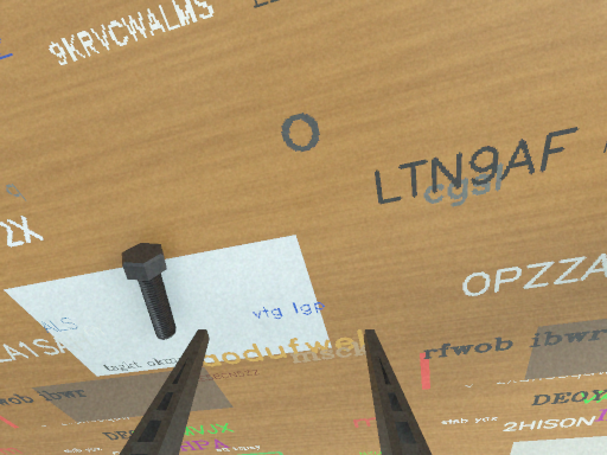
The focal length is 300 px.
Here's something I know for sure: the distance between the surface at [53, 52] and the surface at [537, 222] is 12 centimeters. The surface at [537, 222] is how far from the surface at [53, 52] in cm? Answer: 12 centimeters
